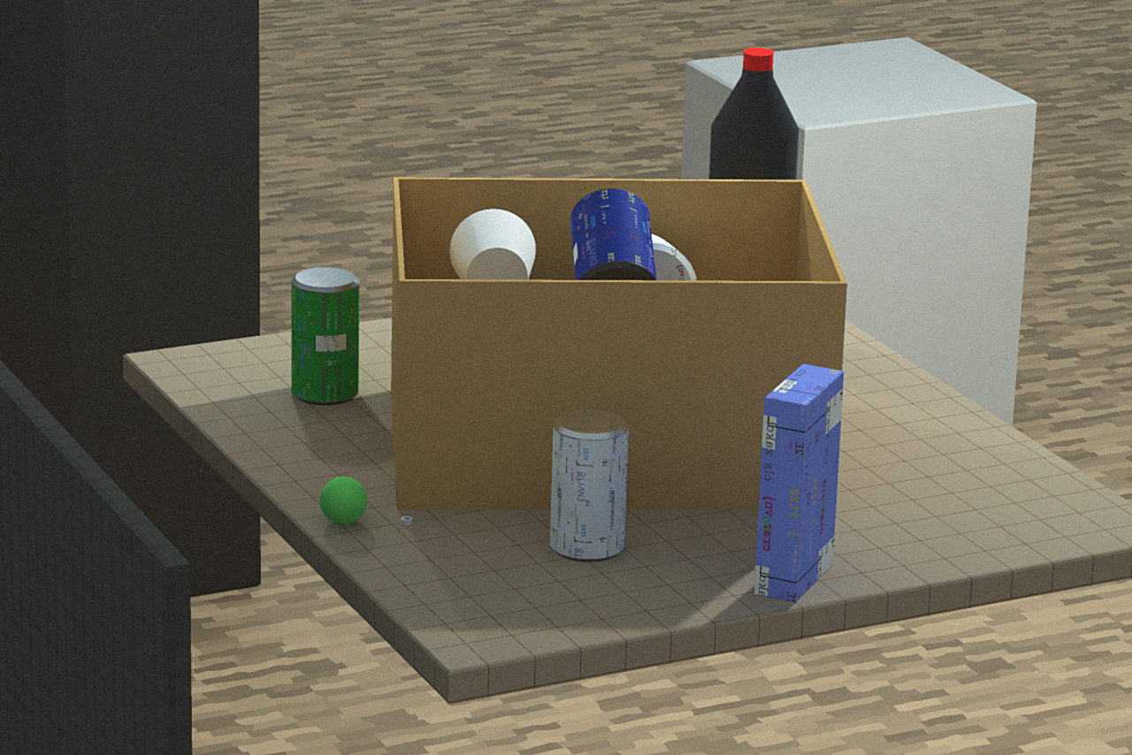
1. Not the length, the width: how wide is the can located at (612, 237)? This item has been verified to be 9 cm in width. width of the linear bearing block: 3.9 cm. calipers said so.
9 cm
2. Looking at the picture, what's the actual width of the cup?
approx. 10 cm
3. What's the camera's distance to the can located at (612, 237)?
approx. 414 cm
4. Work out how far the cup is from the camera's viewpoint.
approx. 422 cm
